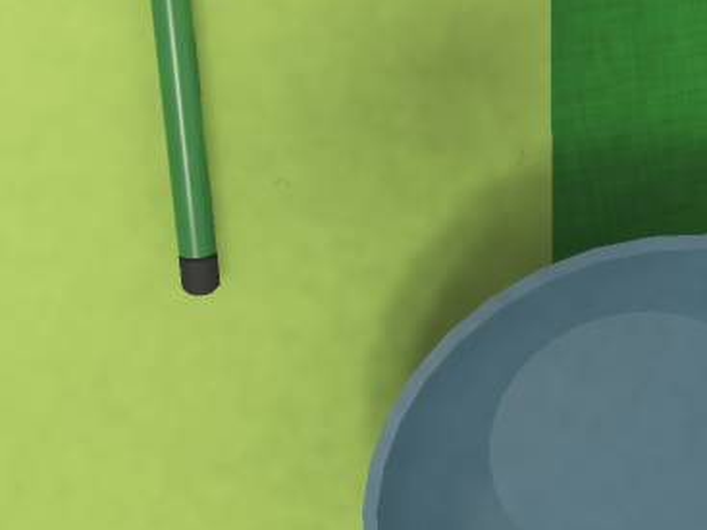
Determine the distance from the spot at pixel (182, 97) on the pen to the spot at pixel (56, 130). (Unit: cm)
3.1
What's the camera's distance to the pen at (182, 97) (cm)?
26.7
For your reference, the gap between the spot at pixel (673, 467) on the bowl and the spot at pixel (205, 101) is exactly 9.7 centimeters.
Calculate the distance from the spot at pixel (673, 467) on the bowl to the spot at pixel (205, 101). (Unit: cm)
9.7
